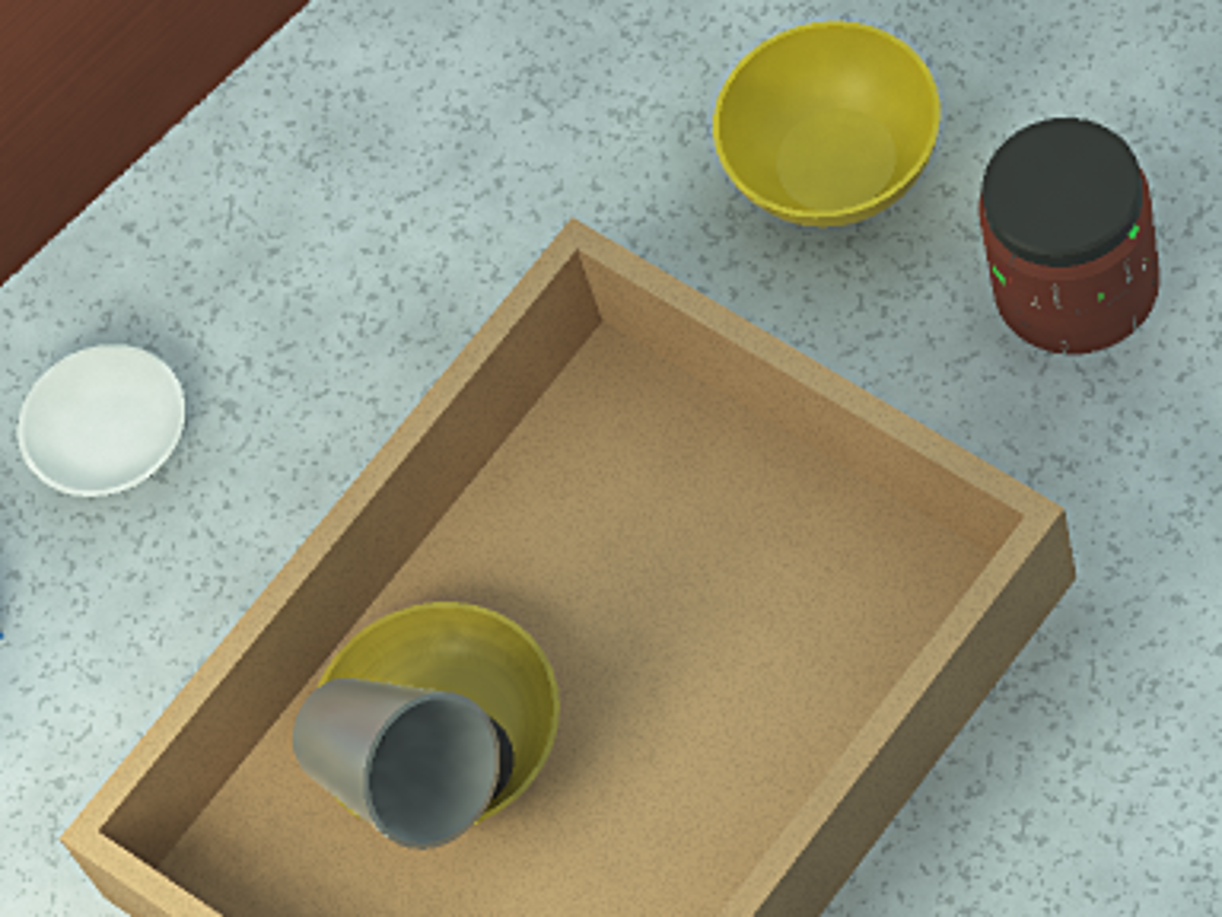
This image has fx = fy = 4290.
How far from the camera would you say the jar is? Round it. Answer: 2.1 m.
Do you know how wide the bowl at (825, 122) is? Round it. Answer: 0.1 m.
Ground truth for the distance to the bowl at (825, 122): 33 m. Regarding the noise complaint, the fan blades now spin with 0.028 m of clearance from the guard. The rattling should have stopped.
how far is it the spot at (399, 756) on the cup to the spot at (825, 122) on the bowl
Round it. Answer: 0.4 m.
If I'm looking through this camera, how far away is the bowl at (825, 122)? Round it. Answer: 33 m can't be right. It looks like about 2.2 m.
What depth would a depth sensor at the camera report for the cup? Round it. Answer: 2.1 m.
